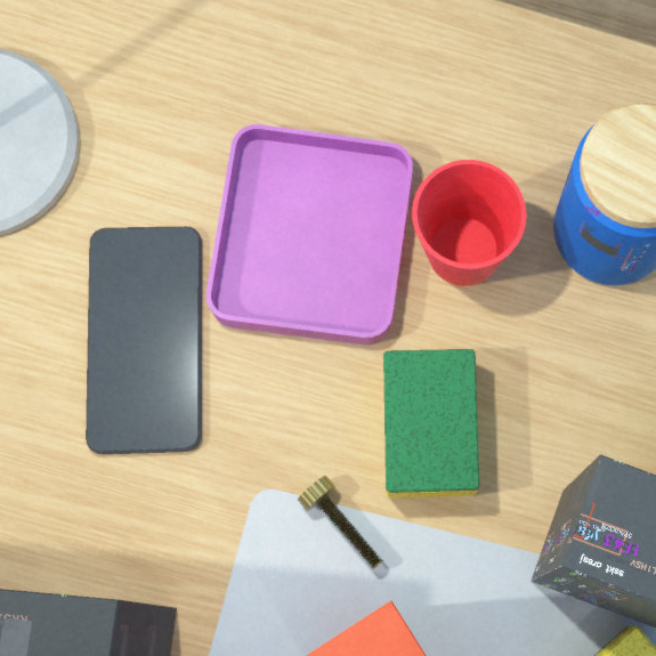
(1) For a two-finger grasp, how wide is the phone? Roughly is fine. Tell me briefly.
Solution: Roughly 7 cm.
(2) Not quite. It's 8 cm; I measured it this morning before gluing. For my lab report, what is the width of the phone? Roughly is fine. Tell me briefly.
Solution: 8 cm wide.
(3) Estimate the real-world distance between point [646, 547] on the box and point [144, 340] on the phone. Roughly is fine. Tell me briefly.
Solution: 41 cm
